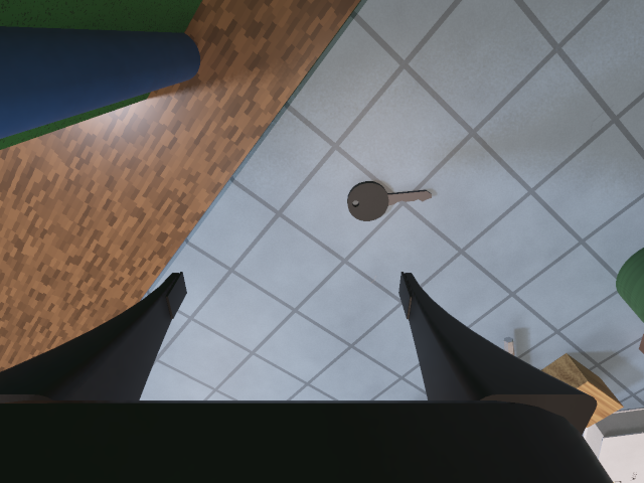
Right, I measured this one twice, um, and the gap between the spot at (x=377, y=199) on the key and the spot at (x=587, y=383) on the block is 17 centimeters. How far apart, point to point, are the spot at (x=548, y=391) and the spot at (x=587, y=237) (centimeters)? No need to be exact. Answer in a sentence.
The spot at (x=548, y=391) and the spot at (x=587, y=237) are 18 centimeters apart.
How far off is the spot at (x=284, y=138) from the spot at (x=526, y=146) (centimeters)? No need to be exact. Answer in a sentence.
As the crow flies, the spot at (x=526, y=146) to the spot at (x=284, y=138) is 11 centimeters.
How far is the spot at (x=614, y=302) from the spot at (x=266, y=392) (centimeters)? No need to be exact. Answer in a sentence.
Measured point to point, the spot at (x=614, y=302) and the spot at (x=266, y=392) are 23 centimeters apart.
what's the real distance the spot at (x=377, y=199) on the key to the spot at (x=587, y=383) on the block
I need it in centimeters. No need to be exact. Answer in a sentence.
The vector from the spot at (x=377, y=199) on the key to the spot at (x=587, y=383) on the block has a length of 17 centimeters.
